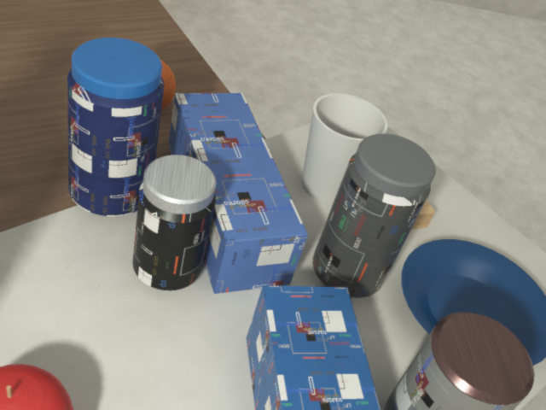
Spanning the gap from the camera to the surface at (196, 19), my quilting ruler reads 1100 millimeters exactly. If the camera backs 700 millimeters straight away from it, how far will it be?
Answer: 1800 millimeters.
